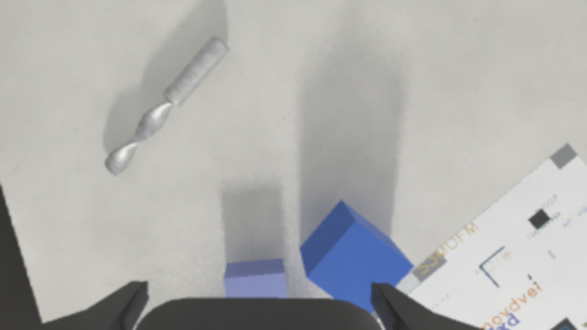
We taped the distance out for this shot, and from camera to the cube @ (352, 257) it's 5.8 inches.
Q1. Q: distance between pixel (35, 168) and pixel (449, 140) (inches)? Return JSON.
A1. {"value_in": 6.6}

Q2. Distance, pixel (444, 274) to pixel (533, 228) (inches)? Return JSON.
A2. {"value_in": 1.6}

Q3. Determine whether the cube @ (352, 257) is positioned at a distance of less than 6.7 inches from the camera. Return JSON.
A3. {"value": true}

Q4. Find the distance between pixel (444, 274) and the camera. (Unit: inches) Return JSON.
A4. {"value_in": 7.1}

